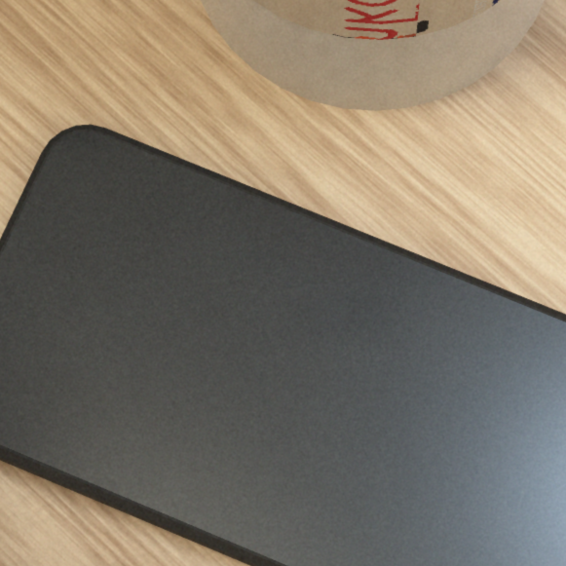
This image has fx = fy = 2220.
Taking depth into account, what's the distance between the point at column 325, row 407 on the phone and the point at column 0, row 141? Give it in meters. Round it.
0.09 m
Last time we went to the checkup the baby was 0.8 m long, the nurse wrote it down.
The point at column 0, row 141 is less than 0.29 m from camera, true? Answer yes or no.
no
